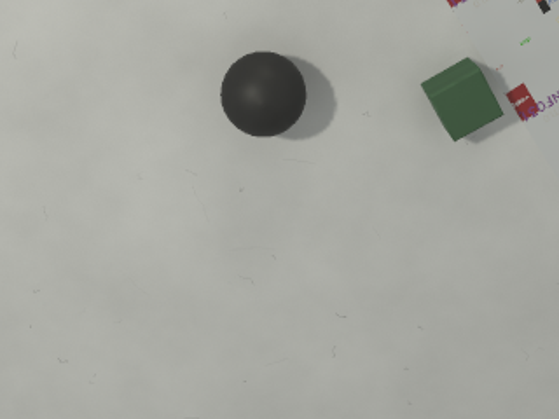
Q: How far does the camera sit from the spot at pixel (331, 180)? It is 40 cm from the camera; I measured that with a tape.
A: 40 cm.
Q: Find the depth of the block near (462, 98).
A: About 36 cm.
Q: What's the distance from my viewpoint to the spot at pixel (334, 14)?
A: About 37 cm.
